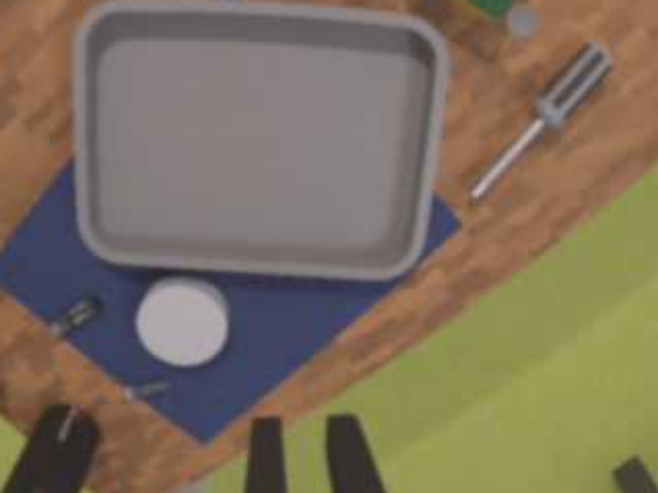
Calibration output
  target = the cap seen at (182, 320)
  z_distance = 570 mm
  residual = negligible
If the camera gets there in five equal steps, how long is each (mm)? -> 114 mm
